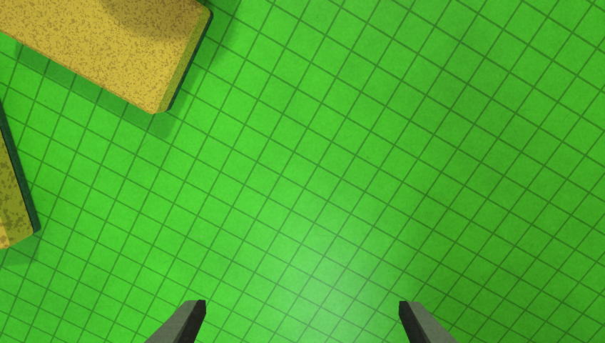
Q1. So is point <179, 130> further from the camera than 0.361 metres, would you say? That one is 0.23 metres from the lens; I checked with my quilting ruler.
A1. no

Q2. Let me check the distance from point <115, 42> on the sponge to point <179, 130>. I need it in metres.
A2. 0.059

